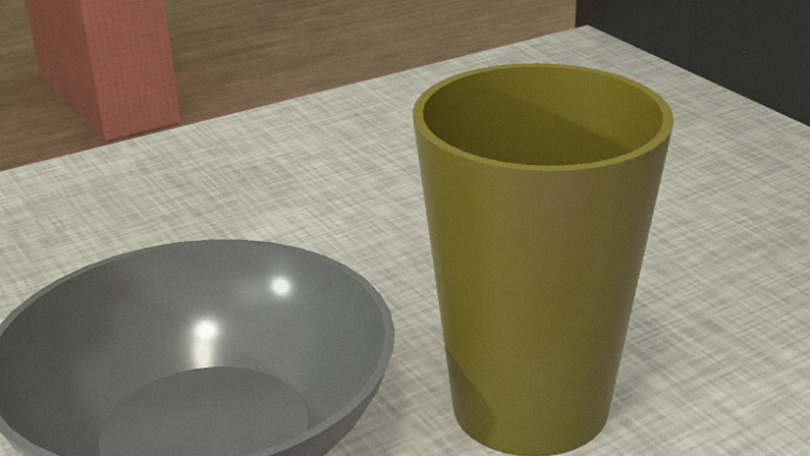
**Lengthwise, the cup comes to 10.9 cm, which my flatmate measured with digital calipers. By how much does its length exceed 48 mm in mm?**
61 mm

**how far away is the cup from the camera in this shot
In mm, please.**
Approx. 290 mm

